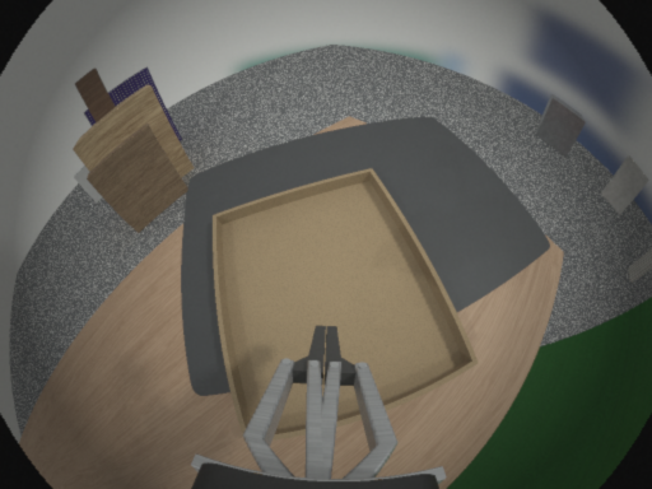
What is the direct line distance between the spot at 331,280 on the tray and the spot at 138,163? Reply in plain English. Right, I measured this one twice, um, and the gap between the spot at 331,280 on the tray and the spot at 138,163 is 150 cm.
The distance from the spot at 331,280 on the tray to the spot at 138,163 is 150 cm.
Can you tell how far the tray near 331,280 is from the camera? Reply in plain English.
The distance between the lens and the tray near 331,280 is 25.6 cm.
